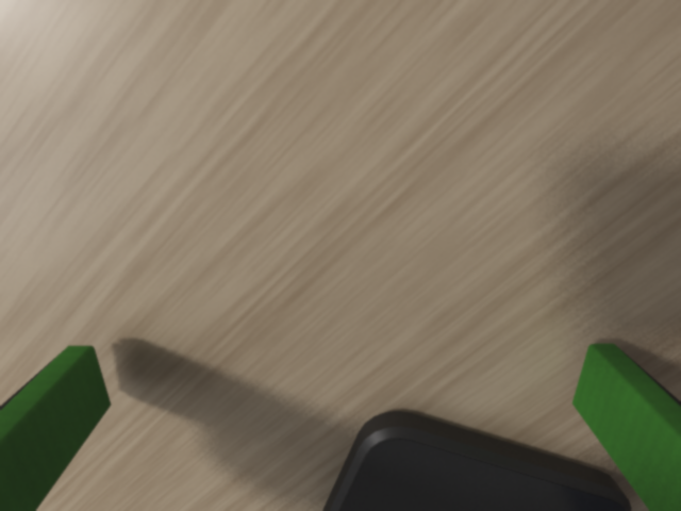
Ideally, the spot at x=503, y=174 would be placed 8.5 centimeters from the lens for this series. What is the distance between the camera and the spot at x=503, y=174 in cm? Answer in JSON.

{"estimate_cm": 7.7}

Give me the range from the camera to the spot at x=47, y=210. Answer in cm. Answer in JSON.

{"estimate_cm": 8.2}

